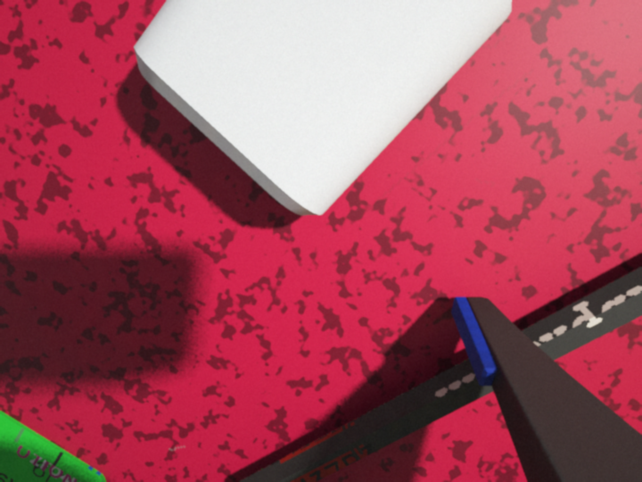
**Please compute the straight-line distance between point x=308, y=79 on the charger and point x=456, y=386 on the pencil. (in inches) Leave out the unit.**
2.5

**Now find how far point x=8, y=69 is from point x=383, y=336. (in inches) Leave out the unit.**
3.6

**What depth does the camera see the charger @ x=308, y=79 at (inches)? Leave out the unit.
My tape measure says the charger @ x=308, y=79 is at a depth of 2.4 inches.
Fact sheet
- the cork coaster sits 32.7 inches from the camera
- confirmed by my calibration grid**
2.4

